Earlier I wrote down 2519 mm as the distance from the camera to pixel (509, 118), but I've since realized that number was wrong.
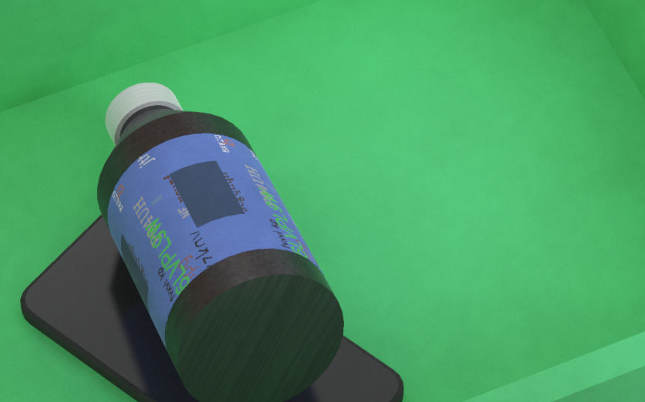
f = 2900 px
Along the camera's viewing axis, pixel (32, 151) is 1162 mm out.
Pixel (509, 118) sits 1169 mm from the camera.
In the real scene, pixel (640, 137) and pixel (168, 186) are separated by 213 mm, point to point.
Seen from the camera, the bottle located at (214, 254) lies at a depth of 1025 mm.
